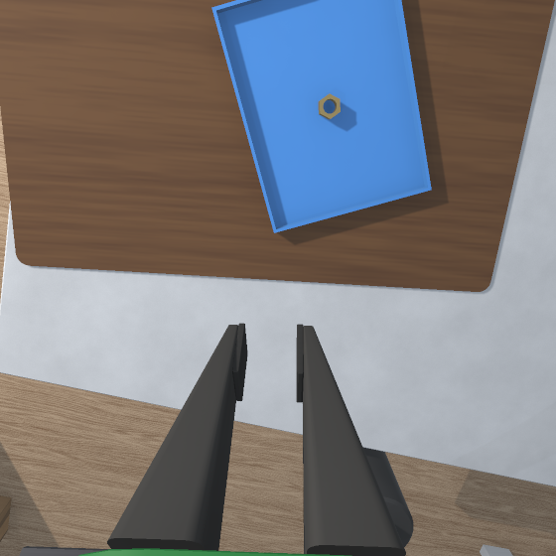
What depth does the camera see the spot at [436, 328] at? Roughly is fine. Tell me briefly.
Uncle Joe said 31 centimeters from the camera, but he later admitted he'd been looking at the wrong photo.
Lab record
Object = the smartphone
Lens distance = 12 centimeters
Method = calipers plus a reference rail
That's 41 centimeters.
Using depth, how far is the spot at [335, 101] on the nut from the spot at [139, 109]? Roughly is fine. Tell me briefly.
That's roughly 15 centimeters.
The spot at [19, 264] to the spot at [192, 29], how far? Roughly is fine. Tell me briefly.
I'd say 24 centimeters.
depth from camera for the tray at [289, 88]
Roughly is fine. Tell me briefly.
Roughly 33 centimeters.
